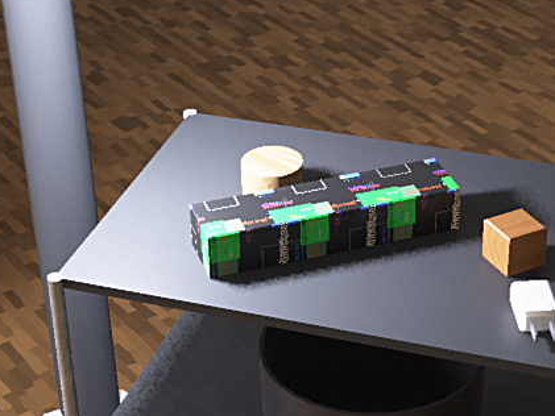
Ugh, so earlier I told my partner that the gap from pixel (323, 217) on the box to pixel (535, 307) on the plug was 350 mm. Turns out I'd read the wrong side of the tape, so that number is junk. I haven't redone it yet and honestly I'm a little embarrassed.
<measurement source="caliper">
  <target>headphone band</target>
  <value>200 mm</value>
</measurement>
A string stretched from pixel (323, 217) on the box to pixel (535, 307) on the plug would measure 167 mm.
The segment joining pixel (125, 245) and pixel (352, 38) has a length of 3005 mm.
